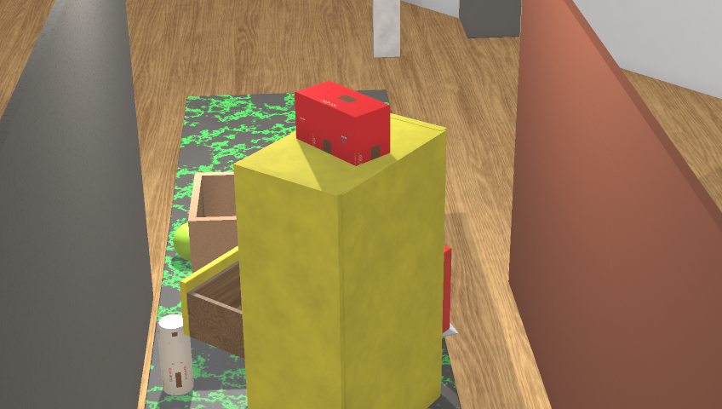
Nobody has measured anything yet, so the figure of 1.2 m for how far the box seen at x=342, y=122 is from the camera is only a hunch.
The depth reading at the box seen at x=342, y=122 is 1.83 m.
